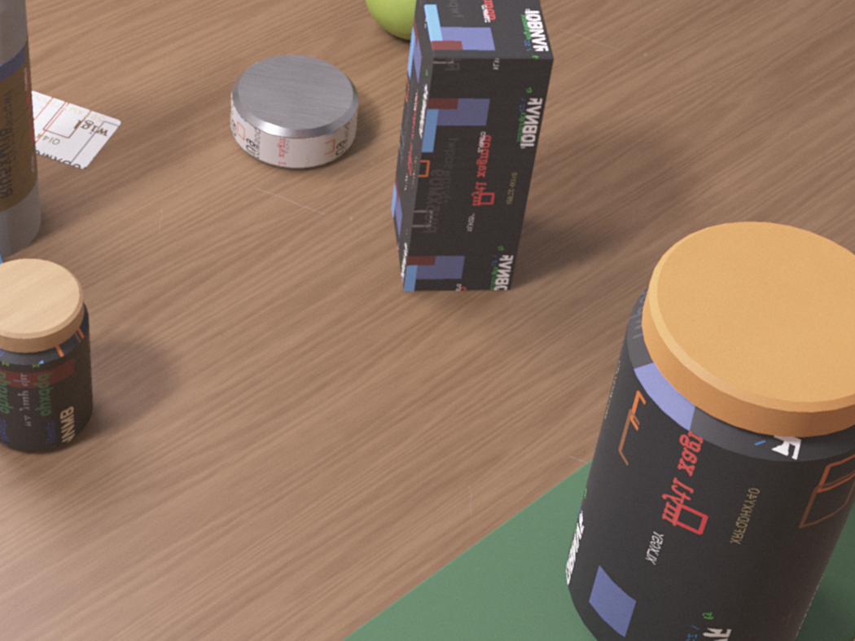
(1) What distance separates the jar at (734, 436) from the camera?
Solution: Around 21 in
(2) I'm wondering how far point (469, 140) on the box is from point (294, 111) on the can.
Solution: Around 7.3 in
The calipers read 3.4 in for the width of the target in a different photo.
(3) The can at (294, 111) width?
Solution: Around 3.3 in
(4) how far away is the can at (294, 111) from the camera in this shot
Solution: Around 48.4 in
